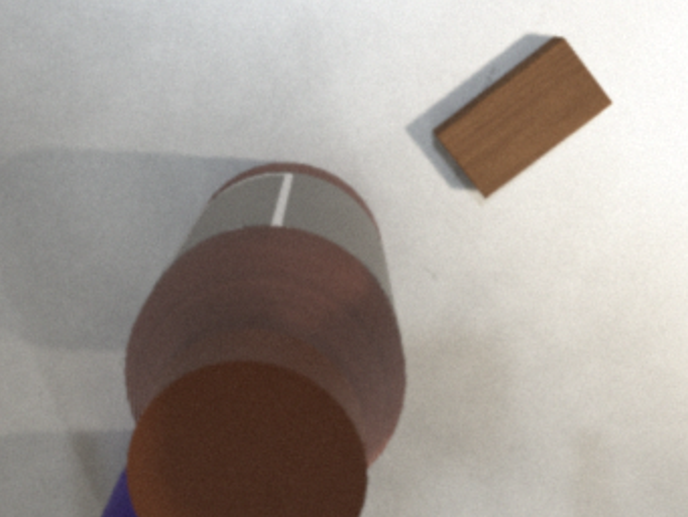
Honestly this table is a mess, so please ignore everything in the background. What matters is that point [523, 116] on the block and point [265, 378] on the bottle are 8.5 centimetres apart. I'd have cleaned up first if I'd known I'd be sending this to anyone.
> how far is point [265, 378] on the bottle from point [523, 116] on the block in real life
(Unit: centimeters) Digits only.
8.5
